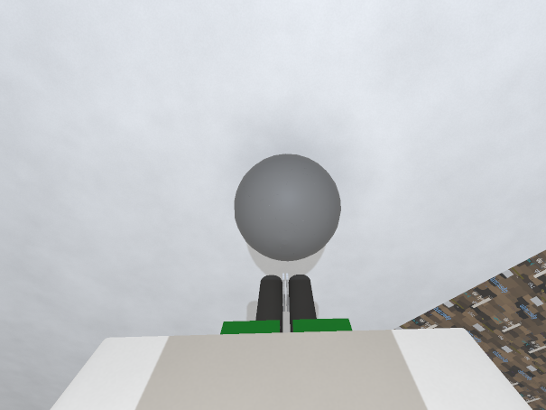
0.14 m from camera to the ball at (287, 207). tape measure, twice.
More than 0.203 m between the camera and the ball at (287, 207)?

no

